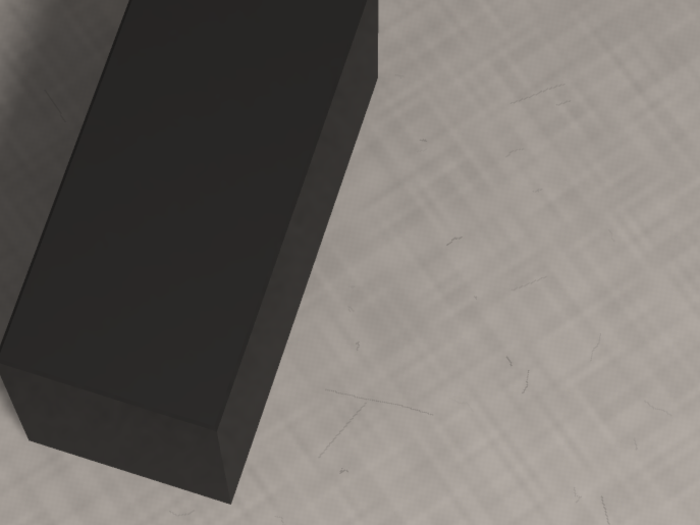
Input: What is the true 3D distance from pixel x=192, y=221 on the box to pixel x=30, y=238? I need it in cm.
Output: I'd say 9 centimetres.
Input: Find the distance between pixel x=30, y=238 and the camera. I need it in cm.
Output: I'd say 75 centimetres.
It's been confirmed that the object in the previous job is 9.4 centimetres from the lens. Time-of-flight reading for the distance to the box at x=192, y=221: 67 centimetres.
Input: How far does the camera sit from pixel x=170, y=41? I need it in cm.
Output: Depth: 68 centimetres.
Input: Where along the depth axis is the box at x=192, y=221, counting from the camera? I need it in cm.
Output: Depth: 67 centimetres.
